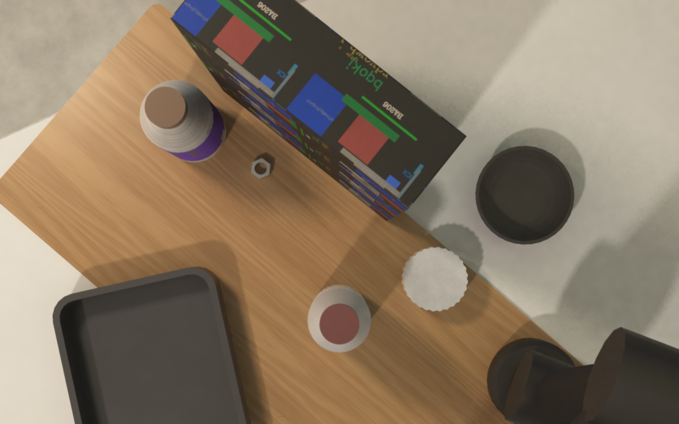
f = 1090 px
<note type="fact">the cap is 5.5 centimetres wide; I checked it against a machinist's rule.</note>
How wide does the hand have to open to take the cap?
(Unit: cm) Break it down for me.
True size ≈ 5.5 cm, as given
There's nothing to calculate: the width is 5.5 cm.
